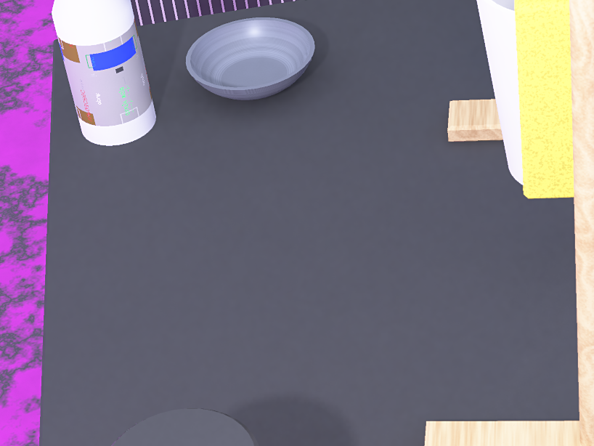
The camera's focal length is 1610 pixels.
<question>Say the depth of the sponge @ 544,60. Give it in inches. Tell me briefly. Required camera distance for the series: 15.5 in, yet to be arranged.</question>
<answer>Maybe 25.7 in.</answer>
